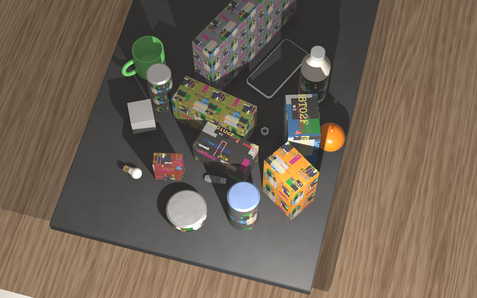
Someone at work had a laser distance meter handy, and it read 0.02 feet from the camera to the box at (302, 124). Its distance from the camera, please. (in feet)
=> That 0.02 feet doesn't fit this picture. I'd estimate 5.7 feet.
